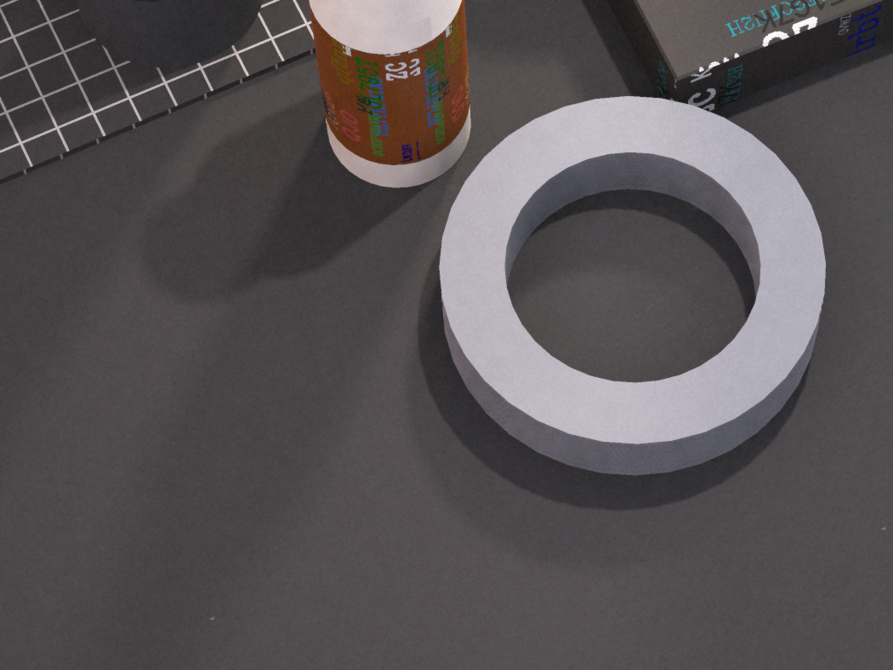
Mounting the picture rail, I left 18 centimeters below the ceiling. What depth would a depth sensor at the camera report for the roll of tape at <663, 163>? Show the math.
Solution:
Real size ~ 11.4 cm
Edges: (442, 302), (825, 268)
Size in the image = sqrt((825 - 442)**2 + (302 - 268)**2) = 385 px
Focal length ~ 3030 px
Depth = focal length * real size / size in the image = 3030 * 11.4 / 385 = 89.7 cm
